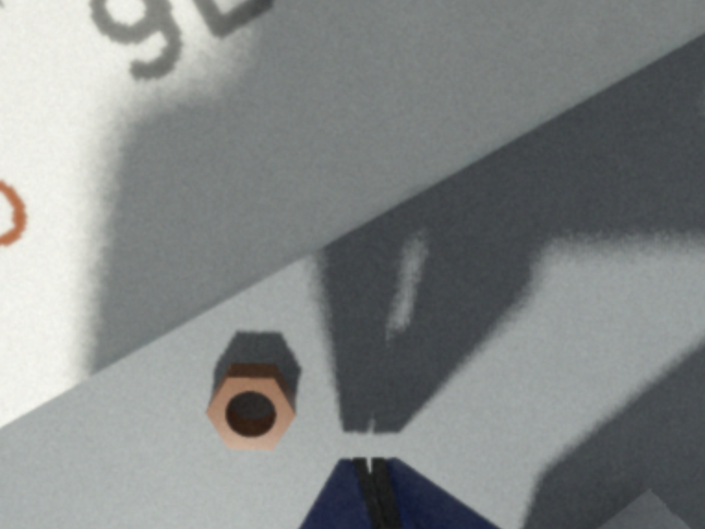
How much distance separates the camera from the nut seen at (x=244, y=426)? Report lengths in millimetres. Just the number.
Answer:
112
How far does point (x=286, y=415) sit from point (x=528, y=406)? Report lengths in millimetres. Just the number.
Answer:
42
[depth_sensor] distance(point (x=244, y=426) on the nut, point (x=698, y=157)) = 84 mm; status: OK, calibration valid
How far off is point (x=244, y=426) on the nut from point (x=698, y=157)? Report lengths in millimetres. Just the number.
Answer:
84
